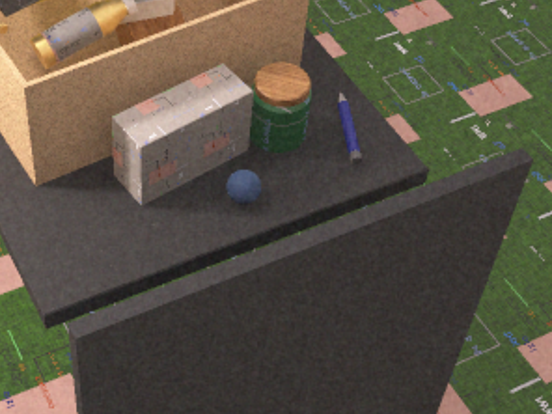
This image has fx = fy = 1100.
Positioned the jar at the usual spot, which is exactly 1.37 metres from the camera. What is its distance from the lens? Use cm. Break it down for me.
Depth ≈ 137.0 cm, as given
No estimate is needed, so the answer is 137.0 cm.
